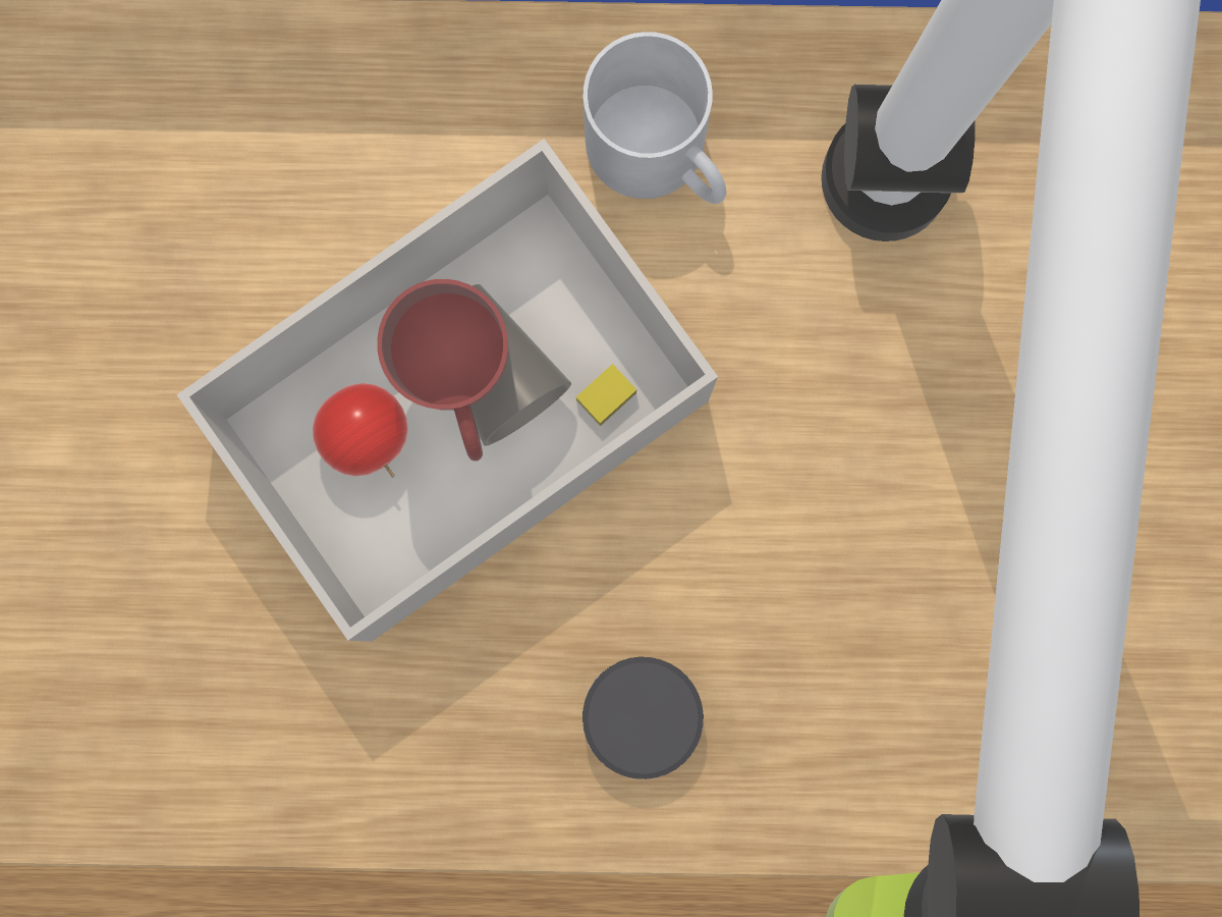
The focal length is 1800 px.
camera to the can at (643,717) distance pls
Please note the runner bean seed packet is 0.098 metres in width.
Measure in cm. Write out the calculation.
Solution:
Actual size ≈ 8.4 cm
Edge pixels: (582, 718), (703, 718)
Apparent size = 703 - 582 = 121 px
Distance = focal length × actual size / apparent size = 1800 × 8.4 / 121 = 125.0 cm
